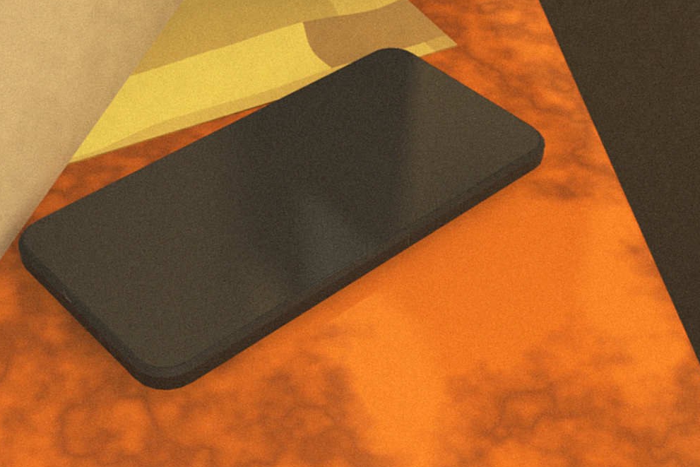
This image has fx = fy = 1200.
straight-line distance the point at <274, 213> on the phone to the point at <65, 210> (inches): 2.5
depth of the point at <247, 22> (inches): 17.6
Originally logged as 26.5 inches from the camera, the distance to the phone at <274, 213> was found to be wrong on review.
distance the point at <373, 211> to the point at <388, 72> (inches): 2.9
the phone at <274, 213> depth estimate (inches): 14.1
